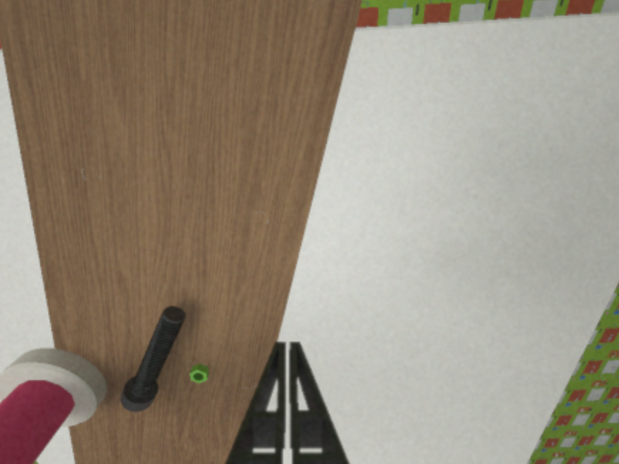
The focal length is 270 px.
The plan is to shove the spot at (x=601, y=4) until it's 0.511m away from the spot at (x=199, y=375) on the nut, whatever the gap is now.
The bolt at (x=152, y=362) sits 0.224m from the camera.
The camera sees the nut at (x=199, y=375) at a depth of 0.263m.
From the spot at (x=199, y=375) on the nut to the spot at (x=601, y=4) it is 1.496m.
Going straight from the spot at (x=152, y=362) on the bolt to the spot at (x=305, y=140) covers 0.227m.
